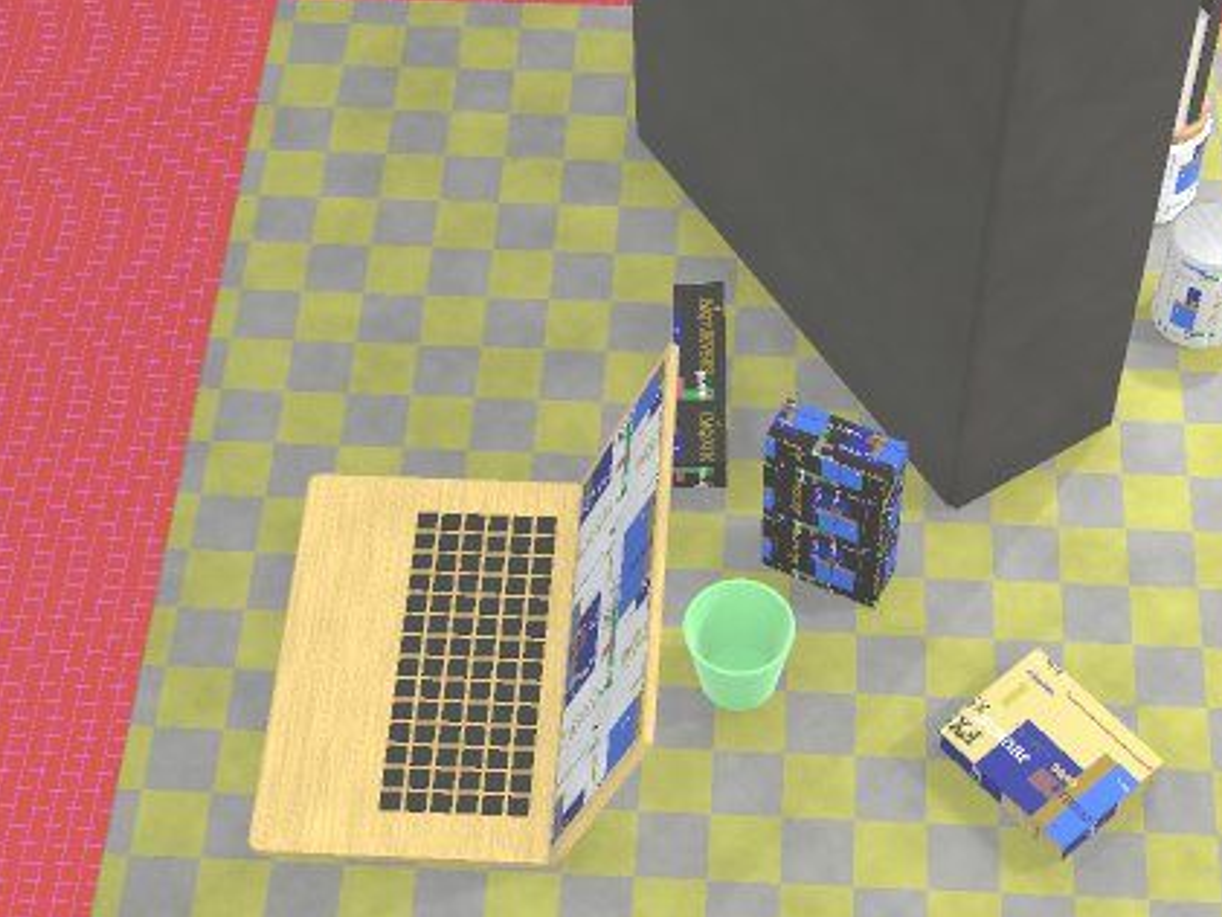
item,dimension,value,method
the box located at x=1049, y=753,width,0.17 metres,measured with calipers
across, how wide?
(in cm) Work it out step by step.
Physical size = 17.0 cm, as given
Answer: 17.0 cm
